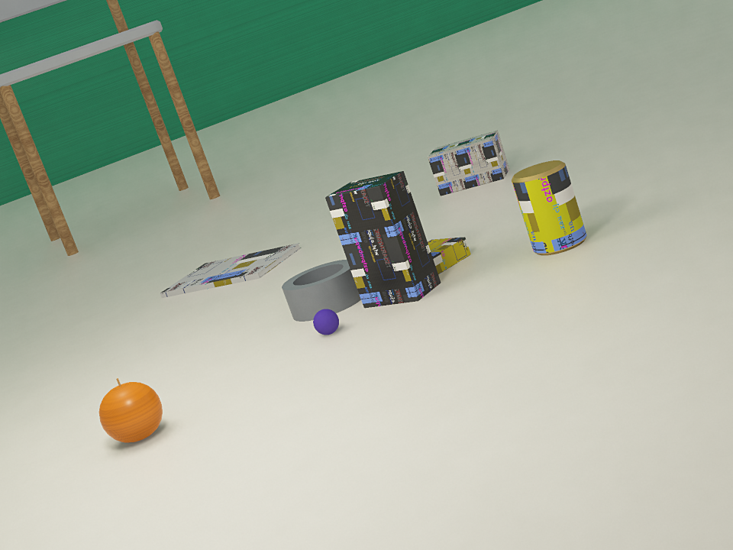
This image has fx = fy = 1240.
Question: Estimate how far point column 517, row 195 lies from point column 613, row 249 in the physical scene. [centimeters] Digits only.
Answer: 15.1

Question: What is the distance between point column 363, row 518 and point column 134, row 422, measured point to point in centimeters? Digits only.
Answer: 46

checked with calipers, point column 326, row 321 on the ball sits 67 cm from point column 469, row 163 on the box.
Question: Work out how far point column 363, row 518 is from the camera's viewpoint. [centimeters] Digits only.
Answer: 103.9

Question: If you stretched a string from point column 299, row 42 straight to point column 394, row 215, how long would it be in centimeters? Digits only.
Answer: 360.9

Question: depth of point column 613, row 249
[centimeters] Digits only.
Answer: 153.3

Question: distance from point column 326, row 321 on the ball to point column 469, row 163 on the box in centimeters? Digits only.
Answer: 67

